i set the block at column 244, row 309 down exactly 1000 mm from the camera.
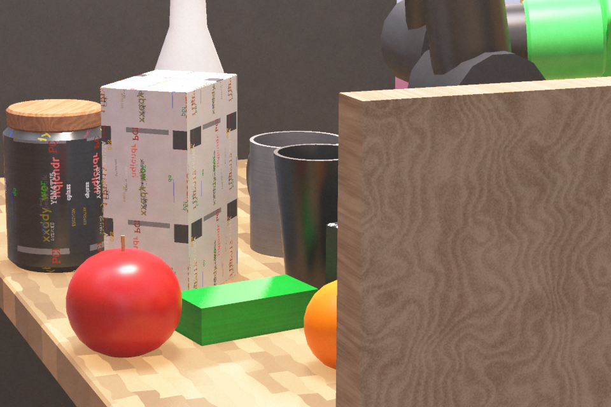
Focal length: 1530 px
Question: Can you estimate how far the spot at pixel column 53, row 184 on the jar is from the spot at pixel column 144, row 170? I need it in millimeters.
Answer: 106

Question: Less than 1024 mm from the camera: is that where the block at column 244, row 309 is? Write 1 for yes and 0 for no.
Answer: 1

